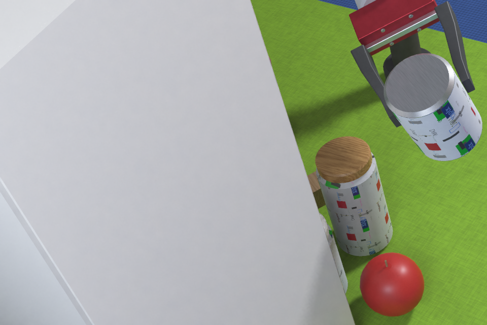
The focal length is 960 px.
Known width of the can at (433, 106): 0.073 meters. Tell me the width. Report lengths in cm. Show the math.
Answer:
Physical size = 7.3 cm (from the question)
So the width is 7.3 cm.
